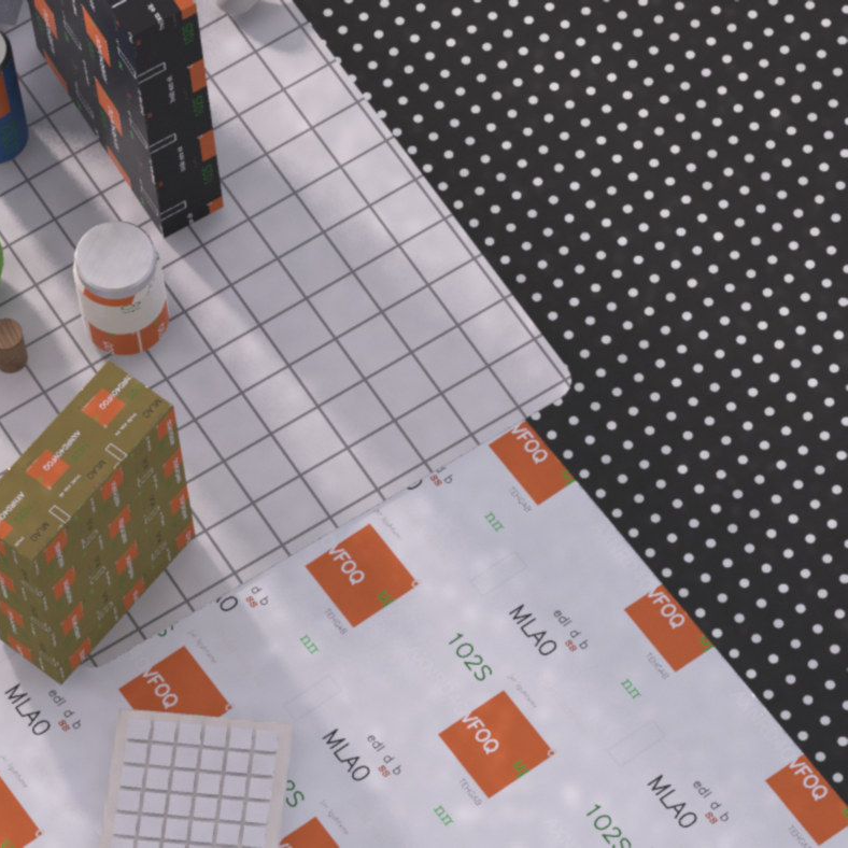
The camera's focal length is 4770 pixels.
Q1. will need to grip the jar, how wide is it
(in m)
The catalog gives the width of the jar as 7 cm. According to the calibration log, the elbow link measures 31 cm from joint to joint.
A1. 0.07

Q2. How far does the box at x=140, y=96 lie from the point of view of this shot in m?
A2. 3.8

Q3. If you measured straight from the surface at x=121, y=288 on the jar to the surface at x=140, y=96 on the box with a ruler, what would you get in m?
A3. 0.16

